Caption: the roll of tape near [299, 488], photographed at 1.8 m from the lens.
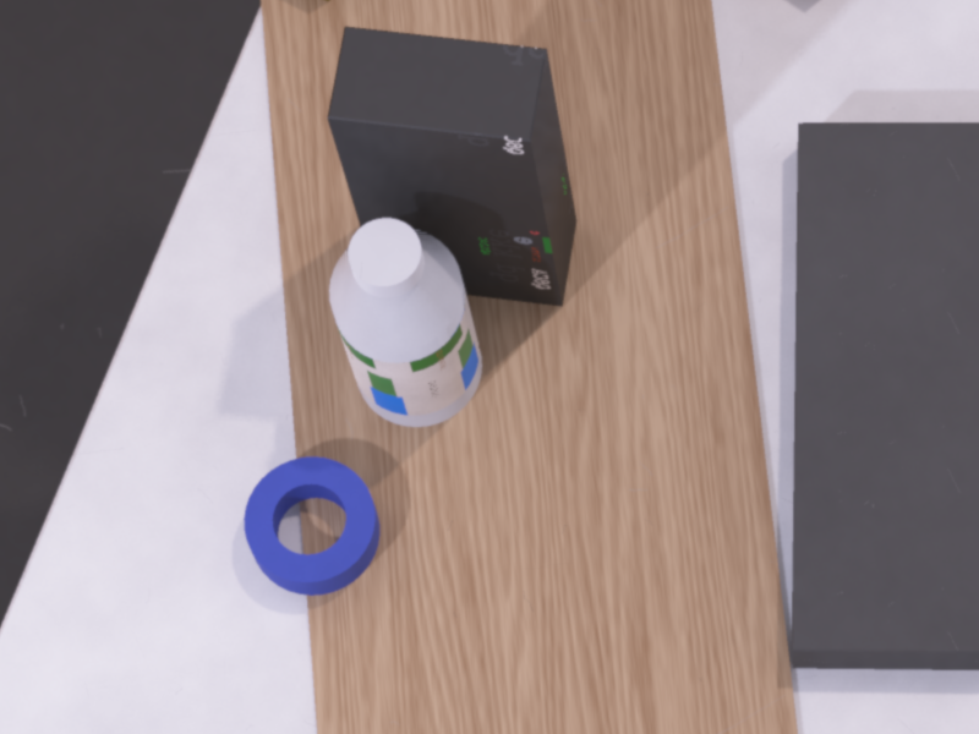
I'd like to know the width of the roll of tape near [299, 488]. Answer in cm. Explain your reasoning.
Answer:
Distance from the camera = 180.0 cm (your figure)
Edge pixels: (251, 550), (372, 502)
Span in pixels = sqrt((372 - 251)^2 + (550 - 502)^2) = 130 px
Focal length: about 4050 px
Actual span = distance from the camera * span in pixels / focal length = 180.0 * 130 / 4050 = 5.8 cm
